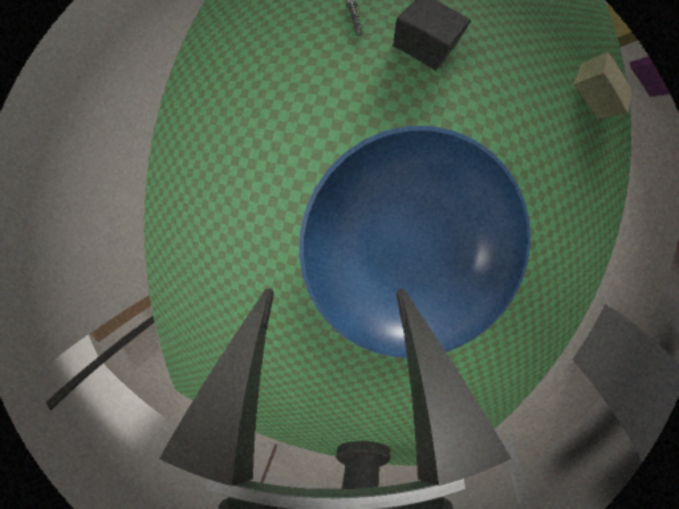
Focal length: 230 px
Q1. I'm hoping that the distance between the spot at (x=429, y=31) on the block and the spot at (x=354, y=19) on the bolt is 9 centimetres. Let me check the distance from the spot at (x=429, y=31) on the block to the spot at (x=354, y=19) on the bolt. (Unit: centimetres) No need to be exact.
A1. 7

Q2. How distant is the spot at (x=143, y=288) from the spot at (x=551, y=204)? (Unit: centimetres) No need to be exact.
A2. 88

